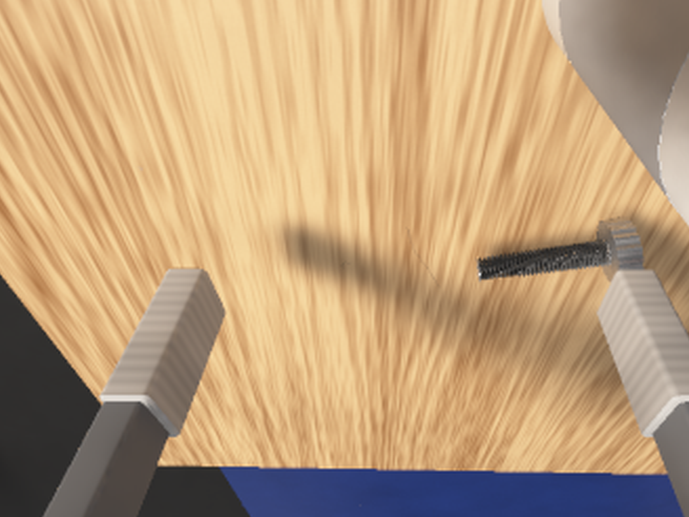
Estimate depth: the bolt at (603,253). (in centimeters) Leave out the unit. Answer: 11.8
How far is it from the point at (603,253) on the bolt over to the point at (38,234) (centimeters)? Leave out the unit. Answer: 17
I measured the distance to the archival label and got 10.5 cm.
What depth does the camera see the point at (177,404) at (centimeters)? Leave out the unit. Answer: 10.4
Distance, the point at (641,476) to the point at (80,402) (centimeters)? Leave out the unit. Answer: 194.4
